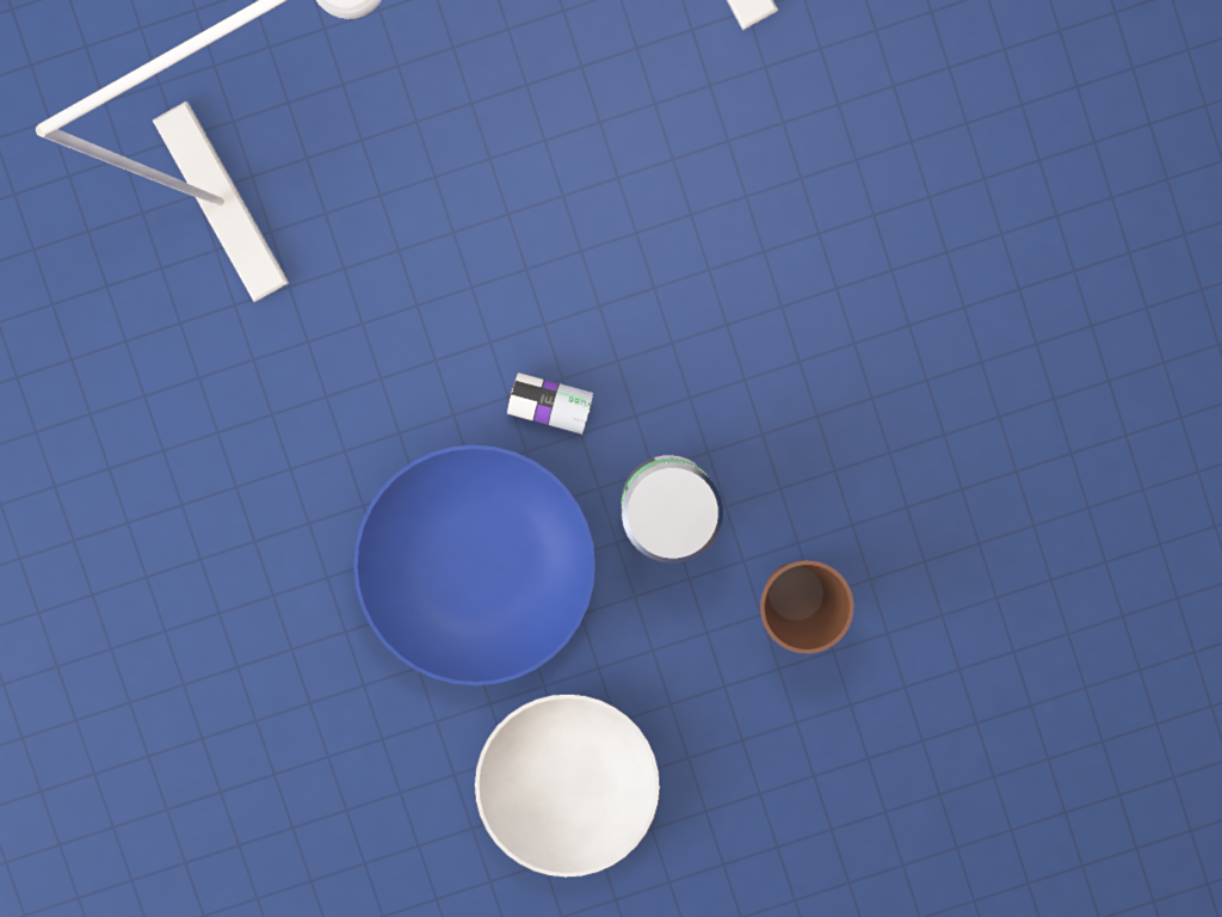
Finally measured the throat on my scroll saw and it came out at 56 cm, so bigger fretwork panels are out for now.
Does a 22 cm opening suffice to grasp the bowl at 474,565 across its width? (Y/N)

Y.

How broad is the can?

Roughly 7 cm.

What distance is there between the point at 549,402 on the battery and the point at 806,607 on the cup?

Roughly 26 cm.

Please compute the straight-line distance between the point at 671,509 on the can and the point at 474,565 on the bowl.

Roughly 19 cm.

